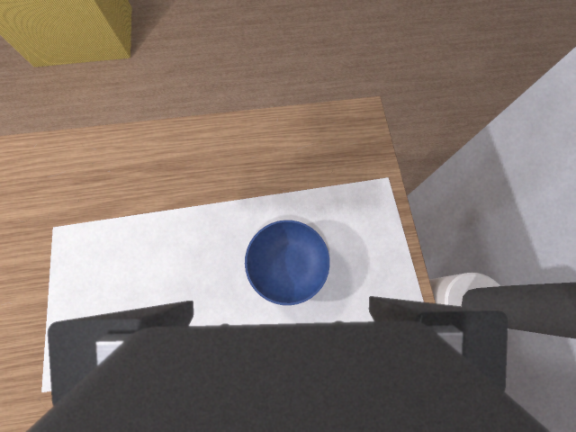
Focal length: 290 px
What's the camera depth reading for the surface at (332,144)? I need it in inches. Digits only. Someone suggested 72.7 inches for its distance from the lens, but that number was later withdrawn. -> 19
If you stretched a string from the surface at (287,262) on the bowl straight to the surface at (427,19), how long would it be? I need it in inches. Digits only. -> 71.2
